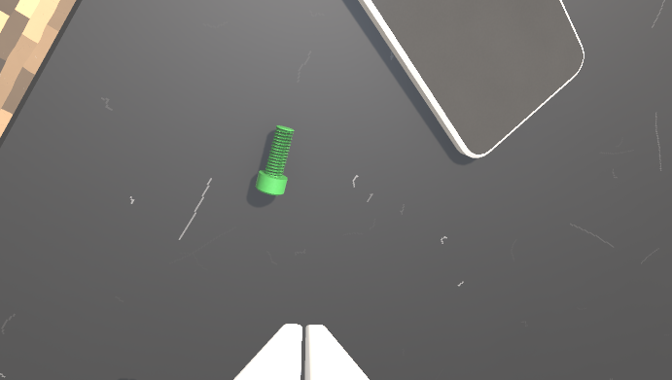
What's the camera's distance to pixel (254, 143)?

about 188 mm

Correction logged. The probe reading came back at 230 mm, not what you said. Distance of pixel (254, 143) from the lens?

230 mm

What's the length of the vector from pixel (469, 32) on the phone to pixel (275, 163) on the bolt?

about 123 mm

